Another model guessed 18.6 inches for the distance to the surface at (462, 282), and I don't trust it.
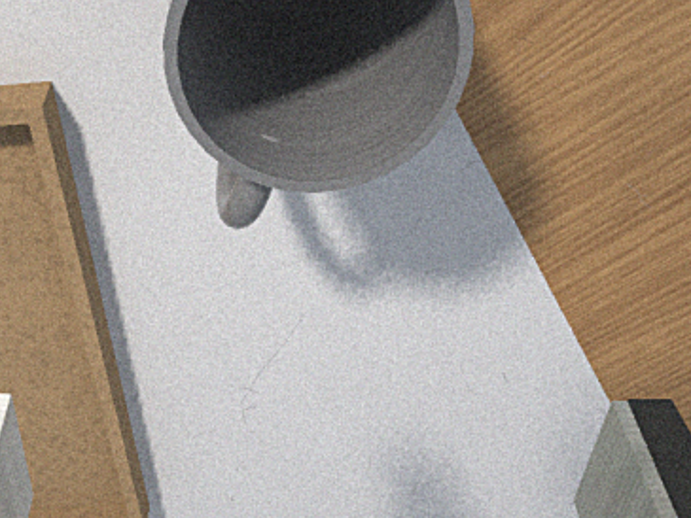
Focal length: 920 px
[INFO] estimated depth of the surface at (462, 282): 15.1 inches
